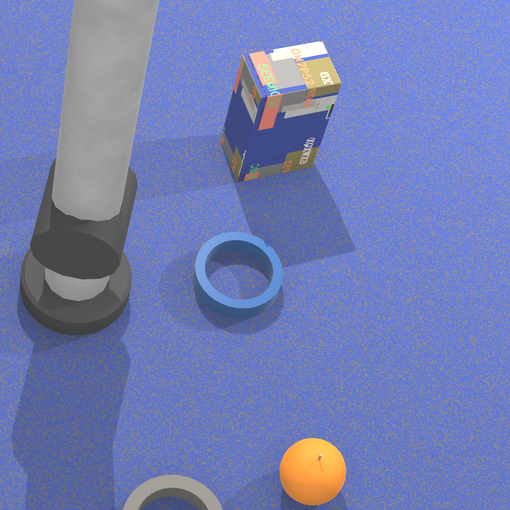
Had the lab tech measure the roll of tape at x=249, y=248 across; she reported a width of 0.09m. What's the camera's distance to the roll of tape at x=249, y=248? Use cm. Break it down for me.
Physical size ≈ 9.0 cm (your figure)
Edges: (195, 261), (279, 289)
Size in pixels = sqrt((279 - 195)^2 + (289 - 261)^2) = 89 px
Focal length ≈ 1530 px
Distance = focal length * physical size / size in pixels = 1530 * 9.0 / 89 = 154.7 cm
